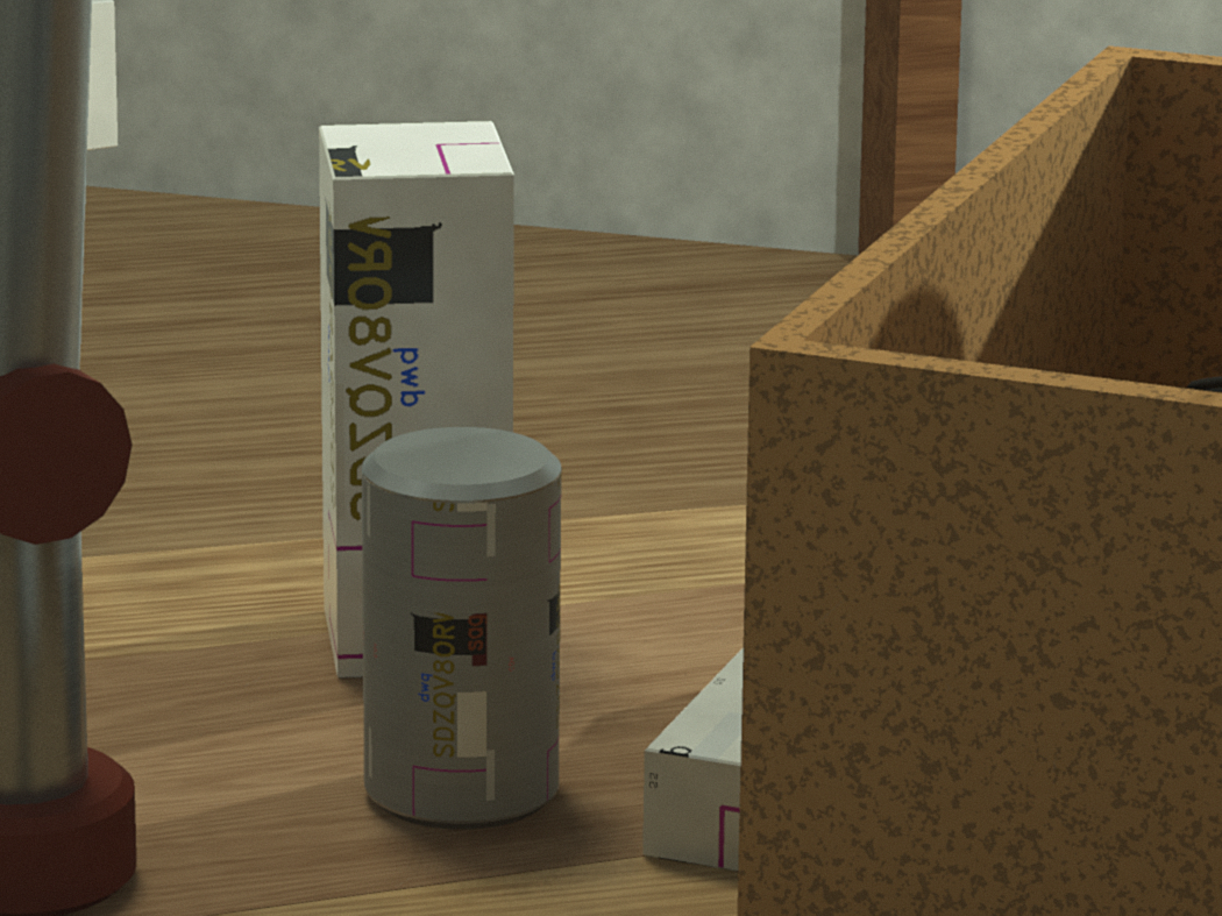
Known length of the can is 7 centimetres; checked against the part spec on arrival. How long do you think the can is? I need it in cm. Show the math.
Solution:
True span ≈ 7.0 cm (your figure)
No estimate is needed, so the answer is 7.0 cm.
